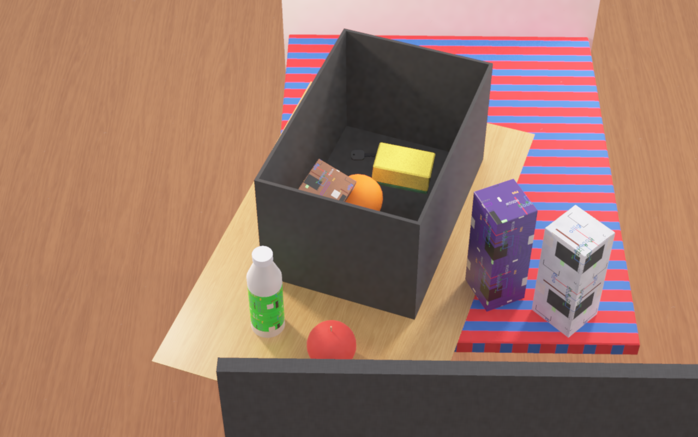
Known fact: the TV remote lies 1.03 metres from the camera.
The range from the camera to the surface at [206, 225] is 3.11 metres.
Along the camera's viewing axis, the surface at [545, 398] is 1.46 metres out.
